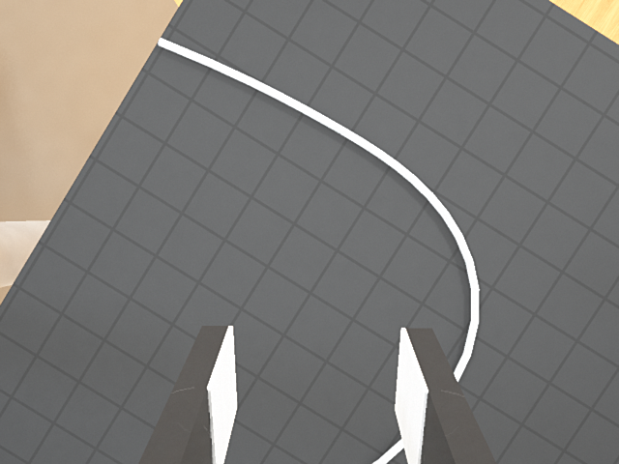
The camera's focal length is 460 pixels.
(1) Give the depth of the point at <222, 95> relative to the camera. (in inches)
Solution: 14.1 inches
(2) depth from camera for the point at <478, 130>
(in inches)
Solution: 14.1 inches
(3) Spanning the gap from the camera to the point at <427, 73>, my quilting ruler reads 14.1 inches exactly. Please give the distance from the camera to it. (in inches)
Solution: 14.1 inches
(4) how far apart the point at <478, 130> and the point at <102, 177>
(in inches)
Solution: 11.8 inches
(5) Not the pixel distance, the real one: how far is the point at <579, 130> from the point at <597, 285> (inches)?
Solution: 4.8 inches
